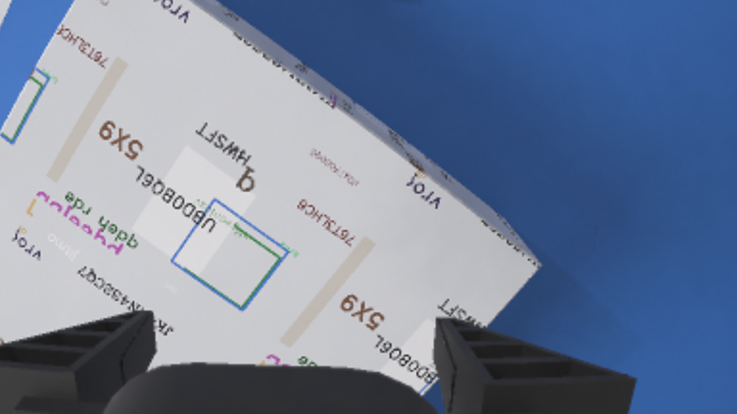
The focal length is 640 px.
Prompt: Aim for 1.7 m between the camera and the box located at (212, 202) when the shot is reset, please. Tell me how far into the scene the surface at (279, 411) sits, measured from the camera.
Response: 0.086 m

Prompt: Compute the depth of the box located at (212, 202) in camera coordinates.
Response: 0.207 m

